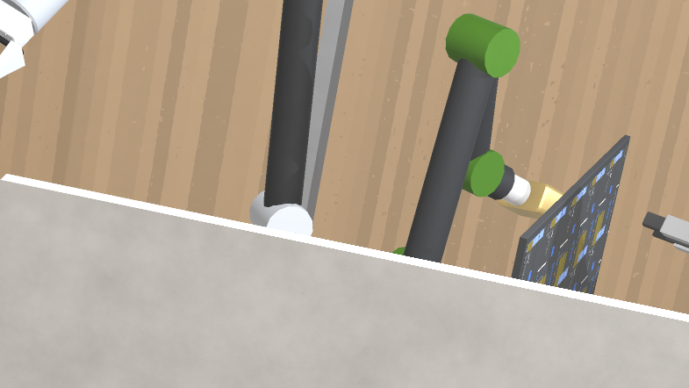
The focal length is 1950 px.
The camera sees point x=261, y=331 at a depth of 5.8 feet.
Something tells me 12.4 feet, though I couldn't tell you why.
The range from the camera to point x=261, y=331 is 5.8 feet.
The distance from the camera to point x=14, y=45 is 8.7 feet.
